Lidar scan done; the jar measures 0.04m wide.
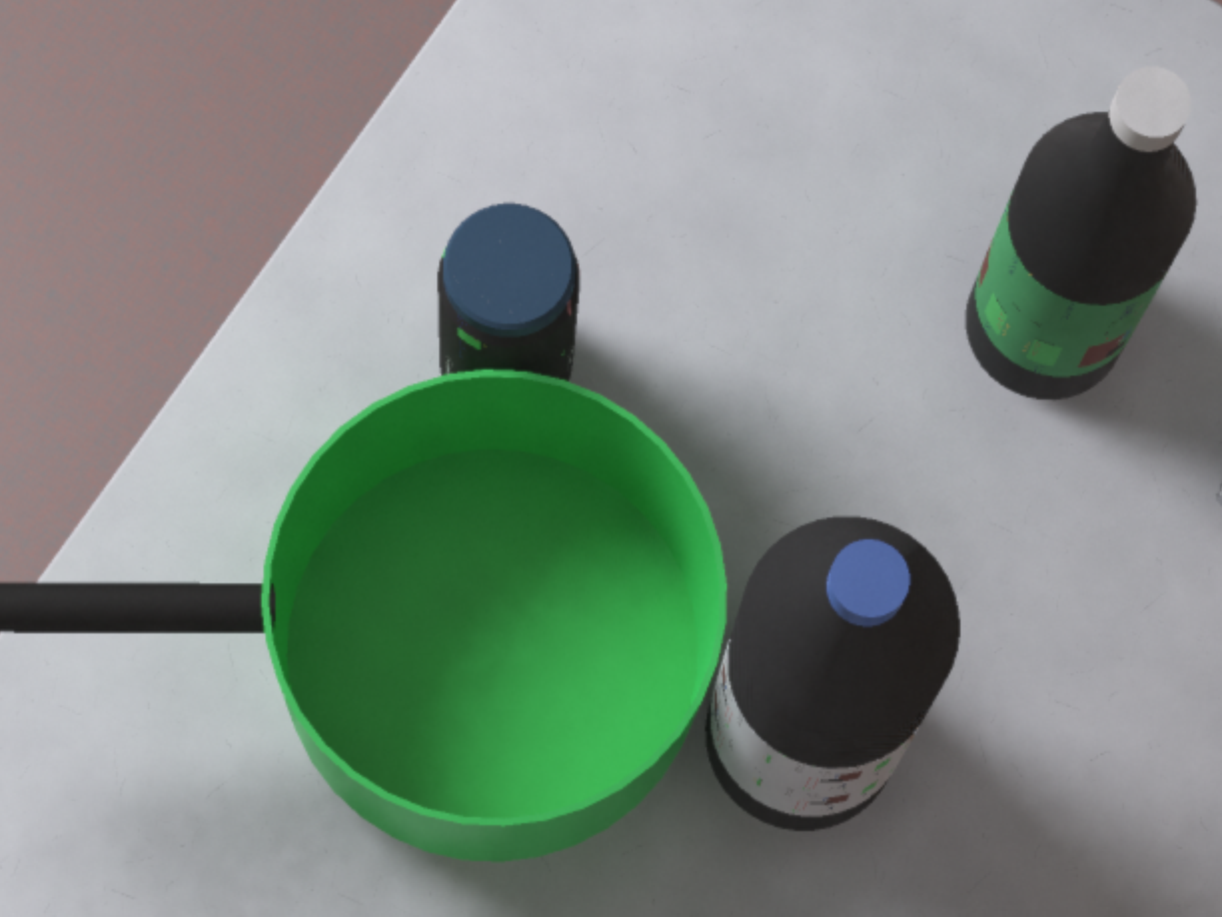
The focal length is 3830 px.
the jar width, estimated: 0.04m.
